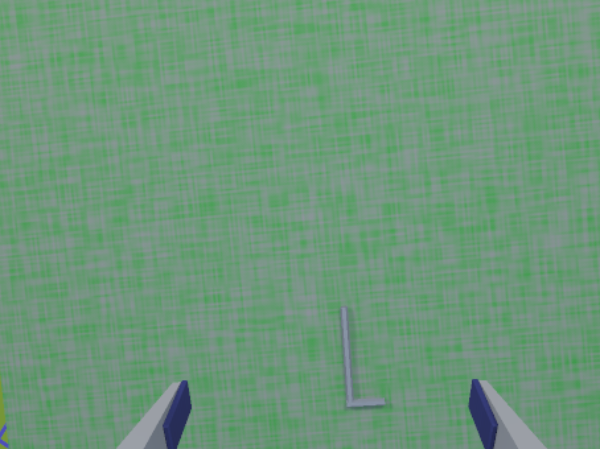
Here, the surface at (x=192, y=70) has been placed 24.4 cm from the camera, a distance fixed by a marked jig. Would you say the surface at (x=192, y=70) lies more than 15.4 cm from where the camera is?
Yes
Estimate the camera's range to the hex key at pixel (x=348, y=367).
~23.2 cm
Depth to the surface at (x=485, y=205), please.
~22.9 cm
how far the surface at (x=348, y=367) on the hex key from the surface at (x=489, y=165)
~12.6 cm
